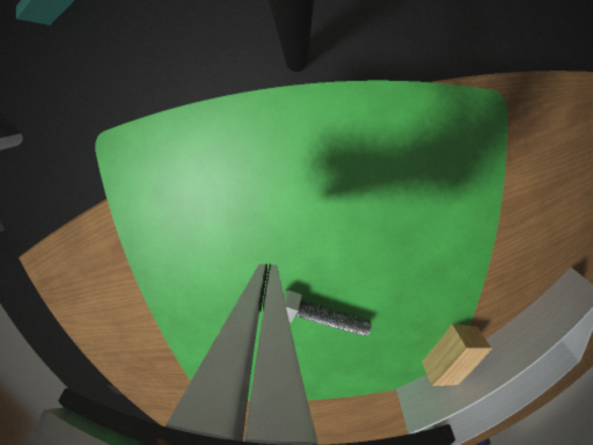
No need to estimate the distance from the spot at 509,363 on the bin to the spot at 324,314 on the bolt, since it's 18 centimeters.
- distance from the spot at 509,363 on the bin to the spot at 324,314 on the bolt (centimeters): 18
